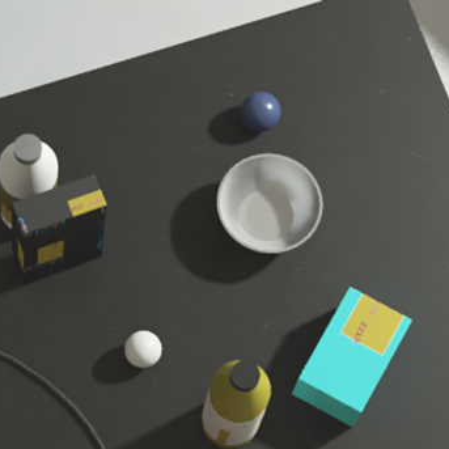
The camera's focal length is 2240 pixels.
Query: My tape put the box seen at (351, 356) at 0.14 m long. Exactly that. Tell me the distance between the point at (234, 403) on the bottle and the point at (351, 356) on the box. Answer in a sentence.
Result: In the real scene, the point at (234, 403) on the bottle and the point at (351, 356) on the box are separated by 0.19 m, point to point.
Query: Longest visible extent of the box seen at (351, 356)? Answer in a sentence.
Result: The overall length of the box seen at (351, 356) works out to 0.14 m.
